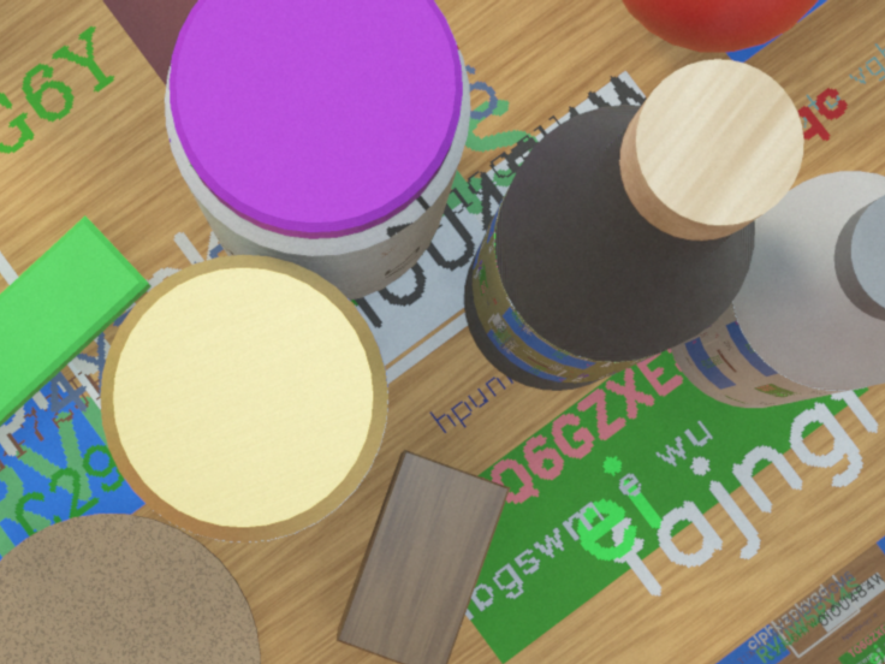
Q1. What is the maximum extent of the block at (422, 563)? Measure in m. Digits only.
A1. 0.059

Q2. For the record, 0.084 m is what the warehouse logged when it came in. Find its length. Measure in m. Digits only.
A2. 0.084

